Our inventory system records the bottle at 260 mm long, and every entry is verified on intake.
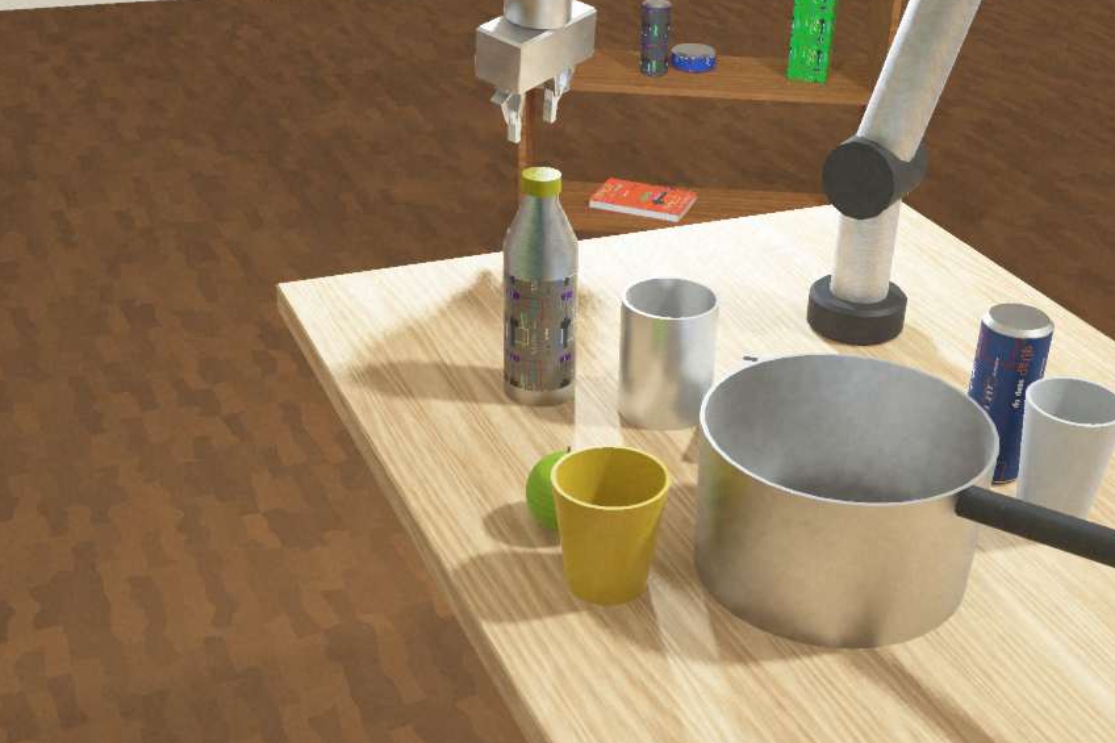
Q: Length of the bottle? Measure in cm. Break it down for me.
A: True size ≈ 26.0 cm, as given
Answer: 26.0 cm
